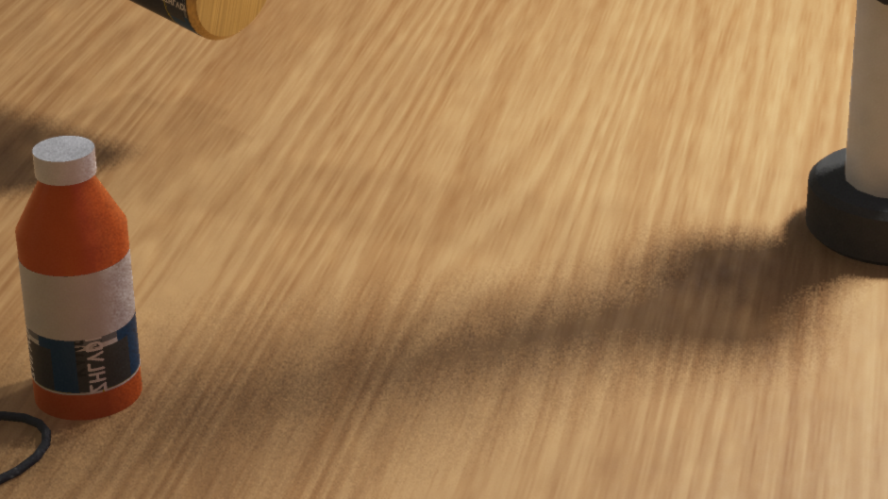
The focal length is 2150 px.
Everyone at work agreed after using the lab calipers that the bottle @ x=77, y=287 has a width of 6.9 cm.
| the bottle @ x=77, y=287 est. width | 6.9 cm |
